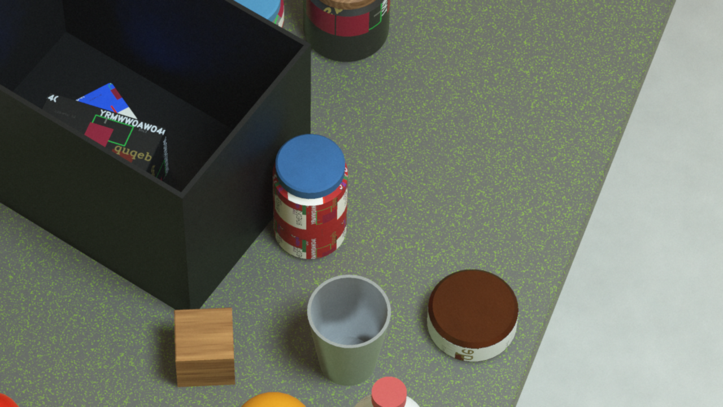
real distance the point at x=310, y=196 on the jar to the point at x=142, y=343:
22 centimeters
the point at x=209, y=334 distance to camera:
258 centimeters
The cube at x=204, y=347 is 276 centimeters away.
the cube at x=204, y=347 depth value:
276 centimeters
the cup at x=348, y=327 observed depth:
282 centimeters
